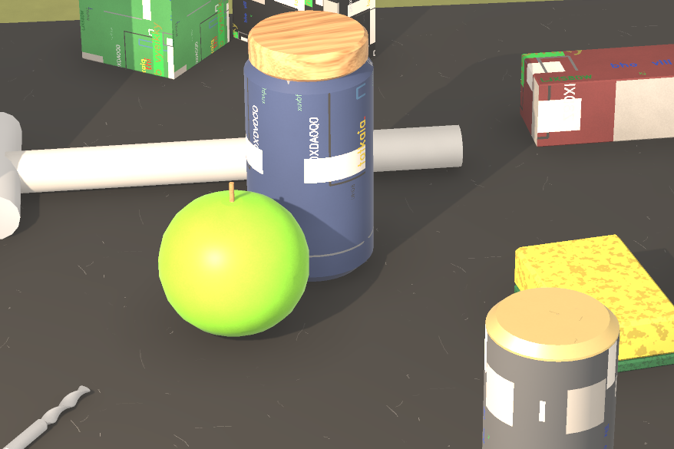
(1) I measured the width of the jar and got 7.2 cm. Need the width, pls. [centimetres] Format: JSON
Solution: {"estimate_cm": 7.2}
